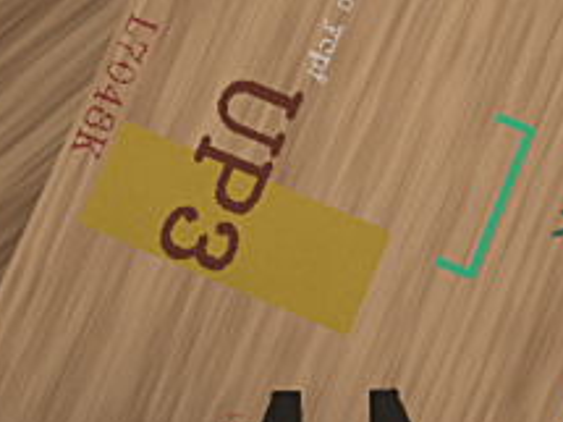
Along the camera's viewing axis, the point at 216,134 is 10 in out.
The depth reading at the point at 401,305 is 10 in.
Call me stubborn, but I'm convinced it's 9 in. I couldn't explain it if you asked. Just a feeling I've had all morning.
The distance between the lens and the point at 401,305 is 10 in.
